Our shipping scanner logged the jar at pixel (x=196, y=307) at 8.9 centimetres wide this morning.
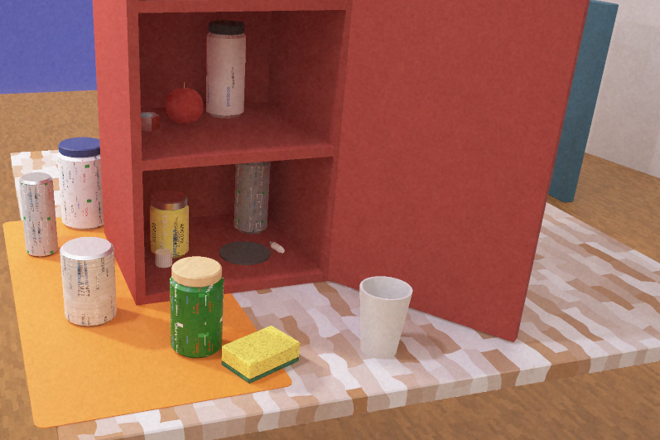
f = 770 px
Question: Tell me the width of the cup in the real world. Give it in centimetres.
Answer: about 7.5 cm

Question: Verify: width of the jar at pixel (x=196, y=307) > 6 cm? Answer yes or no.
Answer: yes

